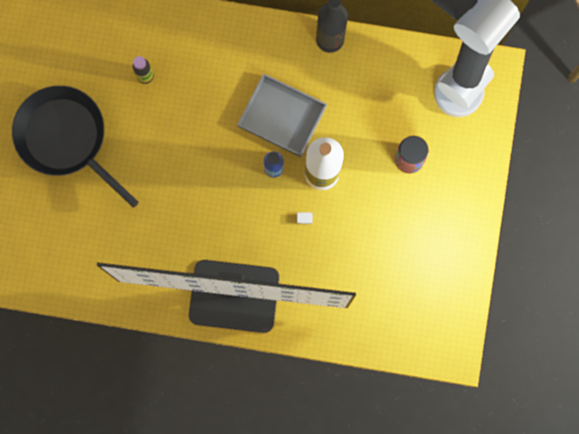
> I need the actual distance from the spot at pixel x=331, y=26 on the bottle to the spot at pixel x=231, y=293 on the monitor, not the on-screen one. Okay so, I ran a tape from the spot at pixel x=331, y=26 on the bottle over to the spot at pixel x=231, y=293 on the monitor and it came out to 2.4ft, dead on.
2.4ft
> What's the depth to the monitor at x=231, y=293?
about 10.2ft
